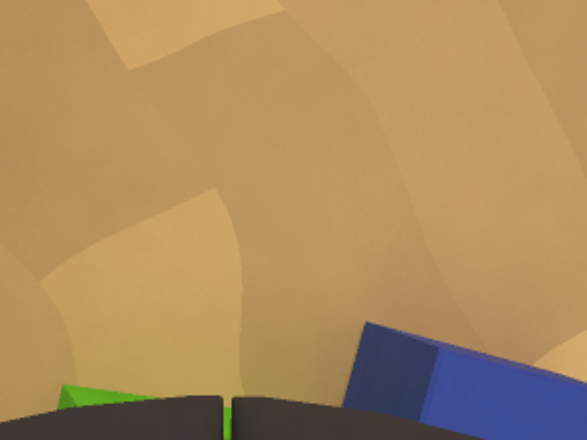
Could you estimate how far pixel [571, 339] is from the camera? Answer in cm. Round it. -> Somewhere near 20 centimeters.
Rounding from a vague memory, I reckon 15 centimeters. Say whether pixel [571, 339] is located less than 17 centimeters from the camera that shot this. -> no
